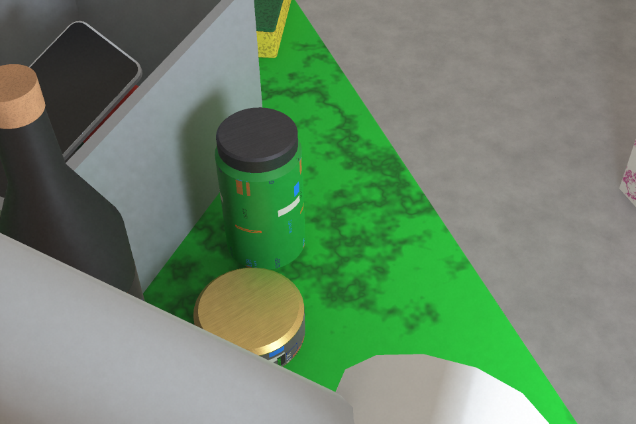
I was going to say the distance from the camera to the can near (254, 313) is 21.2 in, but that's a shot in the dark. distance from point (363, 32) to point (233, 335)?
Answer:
77.5 in.
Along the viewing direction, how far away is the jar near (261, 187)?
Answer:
25.8 in.
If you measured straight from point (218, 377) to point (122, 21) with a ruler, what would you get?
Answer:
24.2 in.
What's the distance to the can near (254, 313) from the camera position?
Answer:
26 in.
